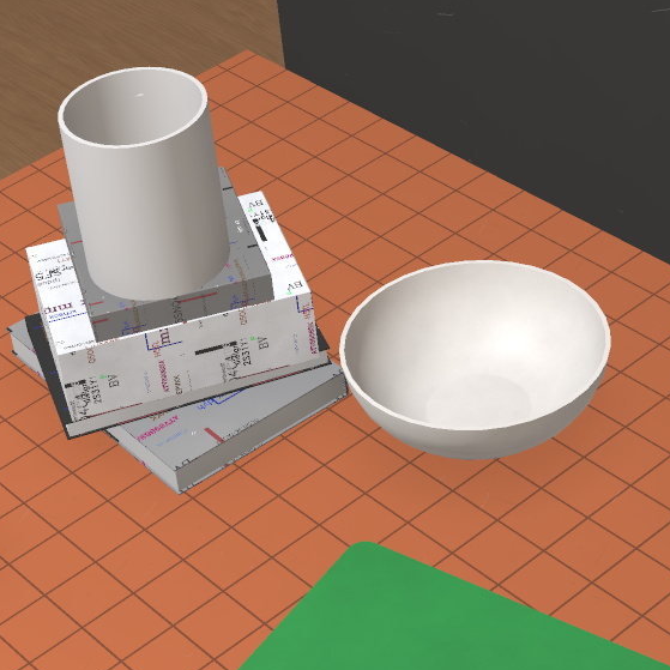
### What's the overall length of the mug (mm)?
Around 138mm

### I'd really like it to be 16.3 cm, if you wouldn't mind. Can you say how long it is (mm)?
Around 138mm

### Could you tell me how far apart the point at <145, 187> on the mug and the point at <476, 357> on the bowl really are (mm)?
Around 261mm

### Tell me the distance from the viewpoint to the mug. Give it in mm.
Around 1187mm

